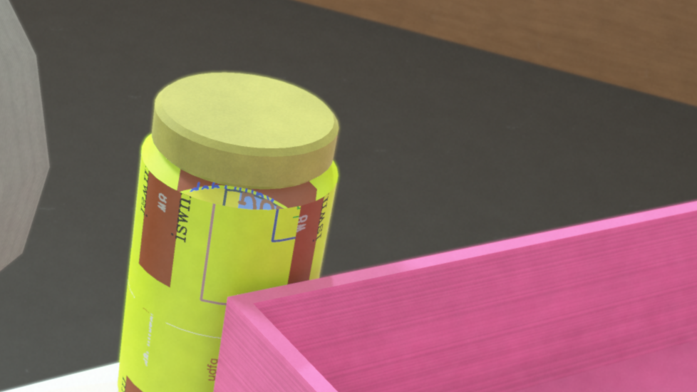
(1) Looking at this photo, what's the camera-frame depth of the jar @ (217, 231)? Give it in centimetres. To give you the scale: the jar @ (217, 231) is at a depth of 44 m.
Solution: It looks closer to 44 cm, so I'd double-check that 44 m.
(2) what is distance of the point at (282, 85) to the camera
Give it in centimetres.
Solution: 47.9 cm.
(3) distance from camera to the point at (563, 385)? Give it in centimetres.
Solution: 55.9 cm.
